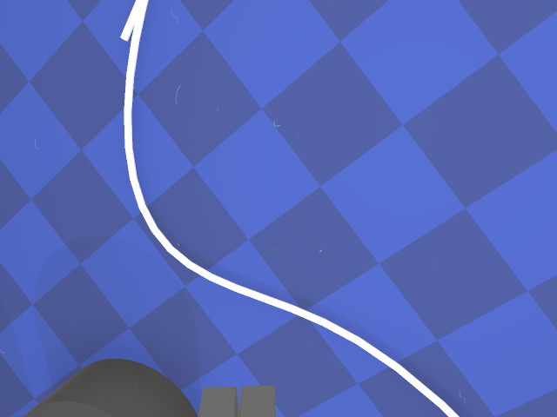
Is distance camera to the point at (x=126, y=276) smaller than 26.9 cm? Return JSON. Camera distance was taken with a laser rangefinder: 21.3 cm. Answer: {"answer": true}
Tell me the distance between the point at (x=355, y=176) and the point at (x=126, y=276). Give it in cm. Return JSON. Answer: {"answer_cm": 12}
